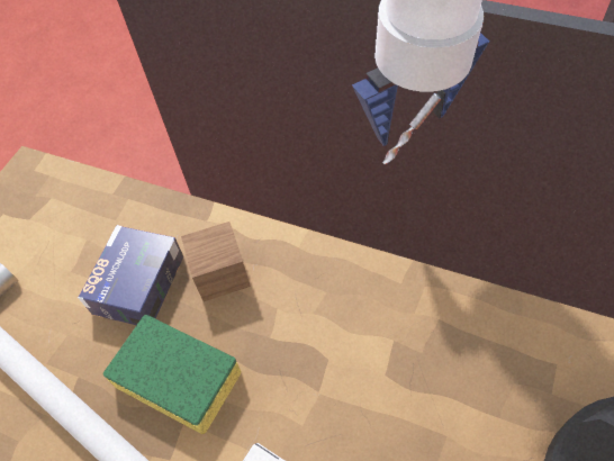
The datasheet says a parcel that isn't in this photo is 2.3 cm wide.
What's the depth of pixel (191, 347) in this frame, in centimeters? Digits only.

52.5

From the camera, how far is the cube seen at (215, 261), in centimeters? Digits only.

55.4

